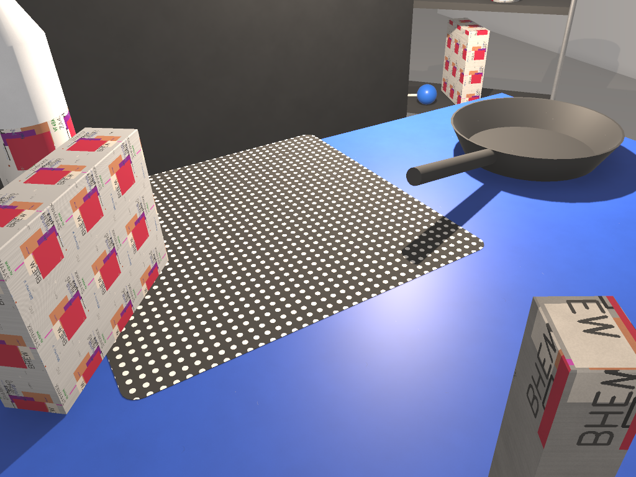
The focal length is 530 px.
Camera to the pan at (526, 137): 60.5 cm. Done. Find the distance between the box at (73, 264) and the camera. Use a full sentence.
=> The box at (73, 264) is at a depth of 30.4 cm.
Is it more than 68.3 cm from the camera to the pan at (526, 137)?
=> no
